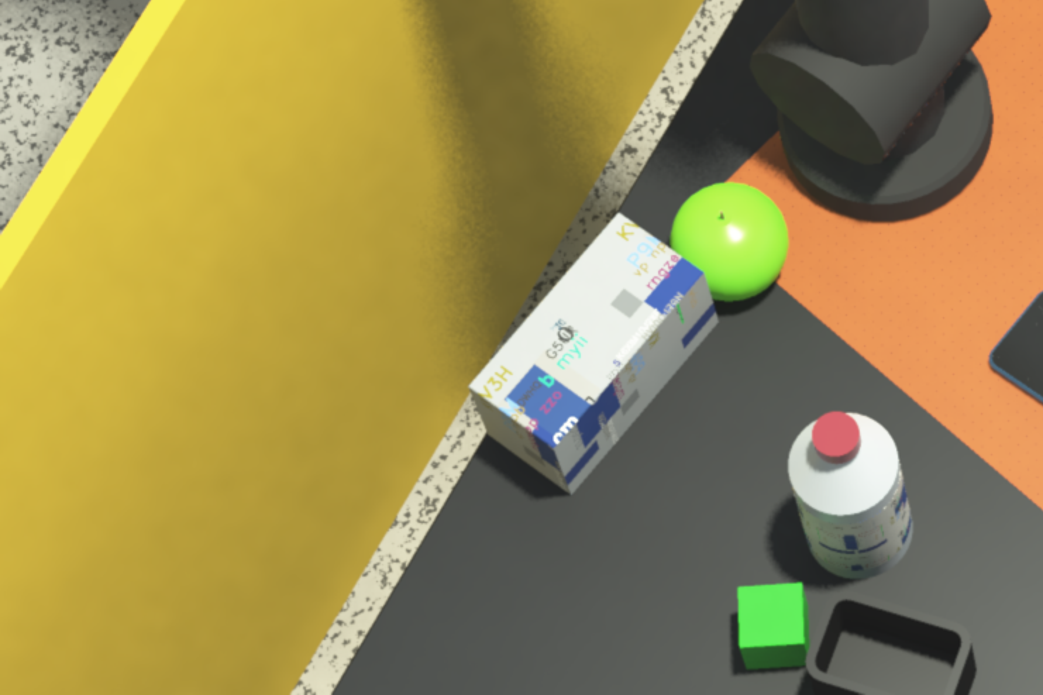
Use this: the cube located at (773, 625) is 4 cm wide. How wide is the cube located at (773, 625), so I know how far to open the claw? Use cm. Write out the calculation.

Actual span = 4.0 cm, as given
So the width is 4.0 cm.
